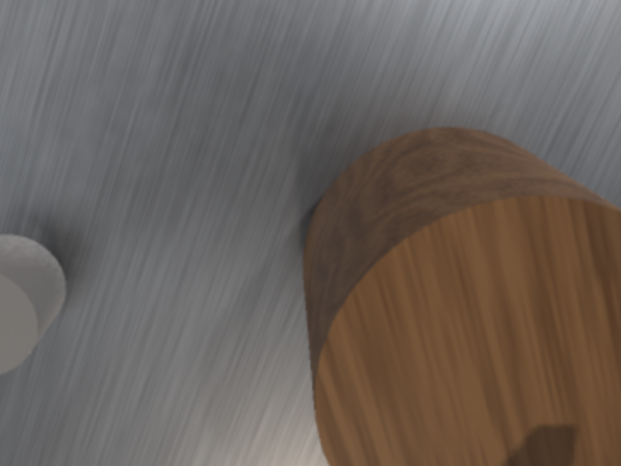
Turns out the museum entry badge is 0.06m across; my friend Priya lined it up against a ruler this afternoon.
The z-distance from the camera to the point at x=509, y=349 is 0.1m.
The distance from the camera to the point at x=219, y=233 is 0.15m.
